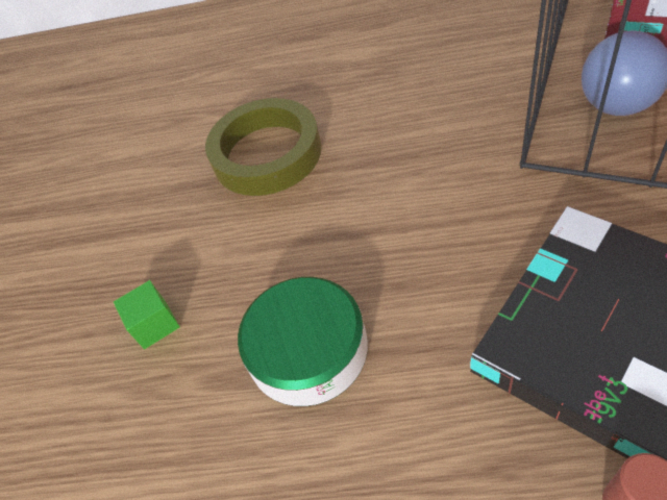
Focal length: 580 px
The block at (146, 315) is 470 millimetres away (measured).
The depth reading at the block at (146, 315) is 470 millimetres.
